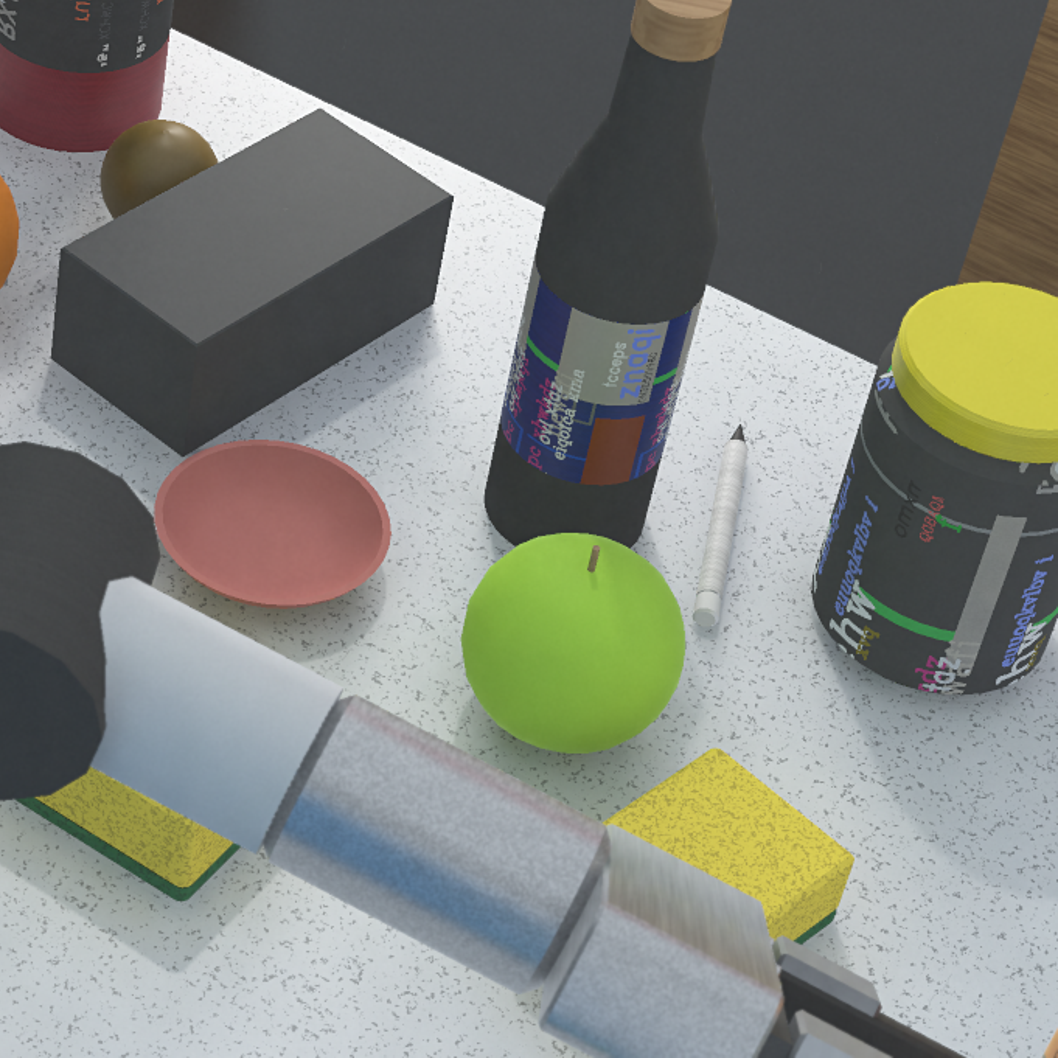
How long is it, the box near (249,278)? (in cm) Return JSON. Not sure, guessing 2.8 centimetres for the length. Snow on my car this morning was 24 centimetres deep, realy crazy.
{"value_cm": 15.4}
